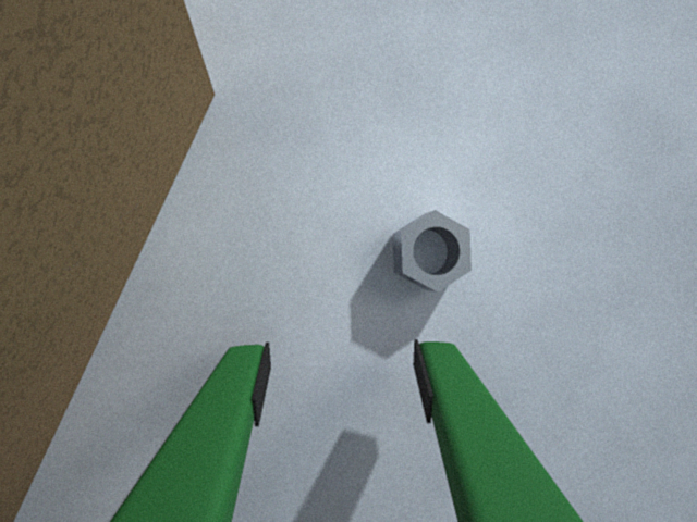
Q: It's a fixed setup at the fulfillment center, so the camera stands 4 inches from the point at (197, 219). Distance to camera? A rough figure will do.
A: 4 inches
